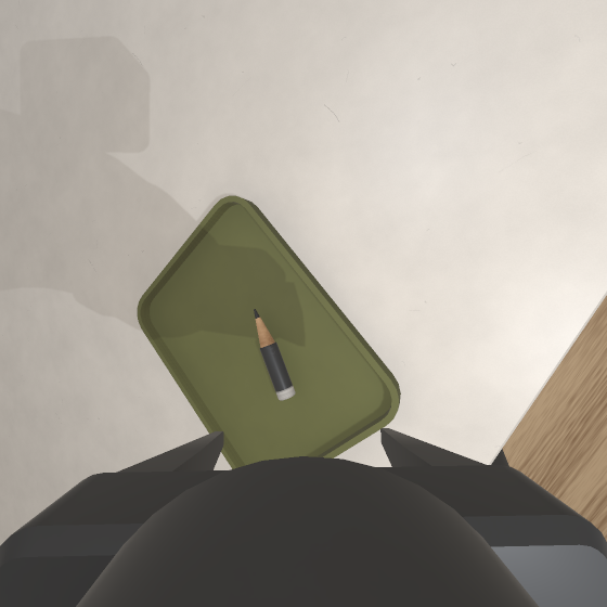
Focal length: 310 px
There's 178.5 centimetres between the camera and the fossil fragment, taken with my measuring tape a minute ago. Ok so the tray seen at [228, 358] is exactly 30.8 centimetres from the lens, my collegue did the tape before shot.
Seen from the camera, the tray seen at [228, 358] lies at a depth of 30.8 centimetres.
